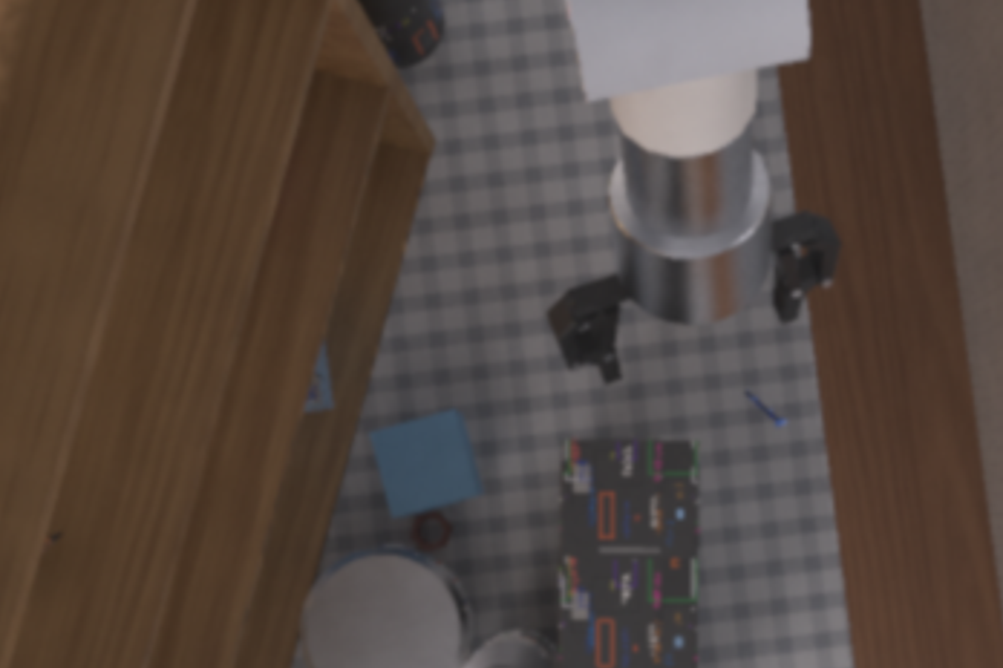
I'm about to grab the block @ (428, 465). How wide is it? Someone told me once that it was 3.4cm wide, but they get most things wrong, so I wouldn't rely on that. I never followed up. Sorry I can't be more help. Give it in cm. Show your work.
Depth ~ 100.9 cm
Edge pixels: (380, 476), (469, 451)
Span in pixels = sqrt((469 - 380)**2 + (476 - 451)**2) = 92 px
Focal length ~ 2020 px
Real span = depth * span in pixels / focal length = 100.9 * 92 / 2020 = 4.6 cm
